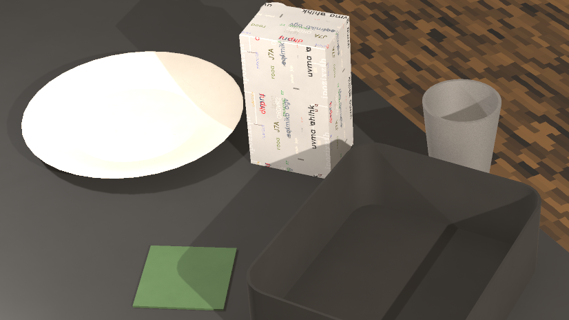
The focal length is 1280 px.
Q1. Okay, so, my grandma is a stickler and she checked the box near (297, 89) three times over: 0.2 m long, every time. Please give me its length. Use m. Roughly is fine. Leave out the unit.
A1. 0.2

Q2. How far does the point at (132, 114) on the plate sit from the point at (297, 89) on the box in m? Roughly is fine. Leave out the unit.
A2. 0.3

